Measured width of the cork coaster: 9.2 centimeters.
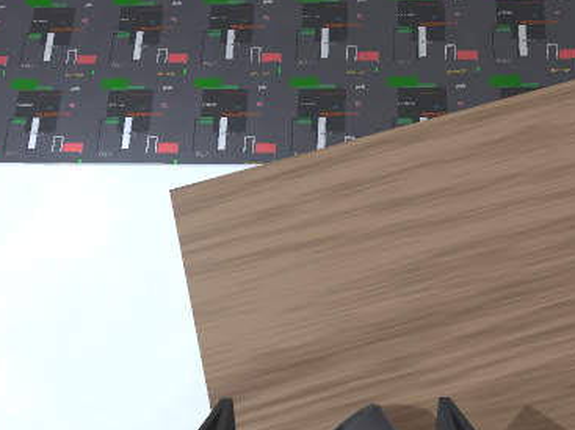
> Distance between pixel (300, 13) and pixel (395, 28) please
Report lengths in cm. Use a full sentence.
Going straight from pixel (300, 13) to pixel (395, 28) covers 24 centimeters.
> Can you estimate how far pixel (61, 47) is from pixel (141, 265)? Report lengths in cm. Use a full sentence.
A straight line from pixel (141, 265) to pixel (61, 47) would be 123 centimeters long.
